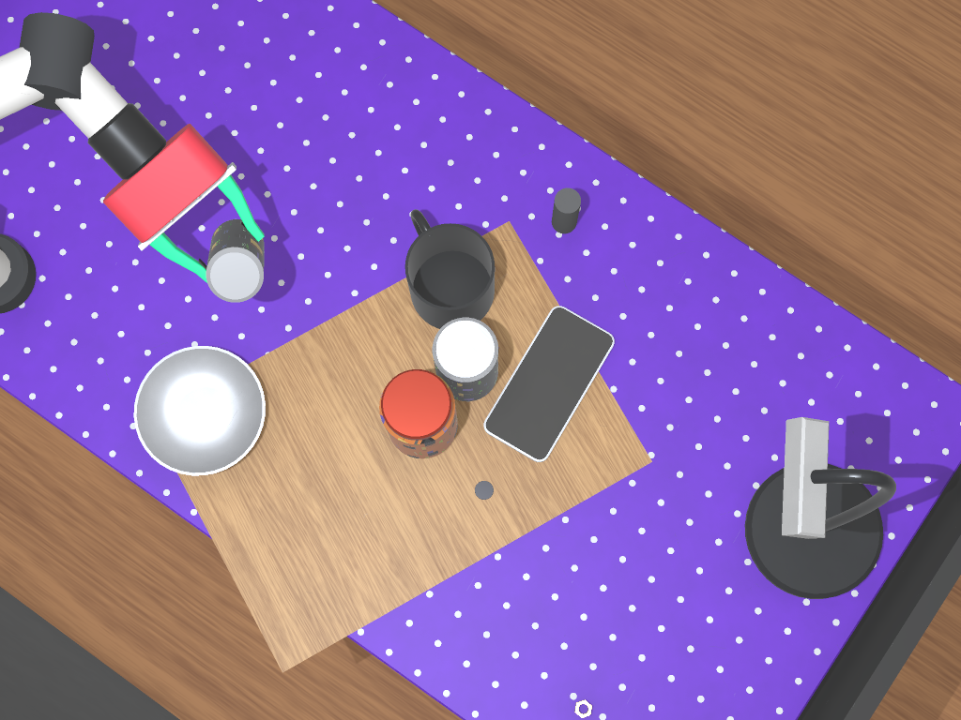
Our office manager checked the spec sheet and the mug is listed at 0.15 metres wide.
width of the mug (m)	0.15
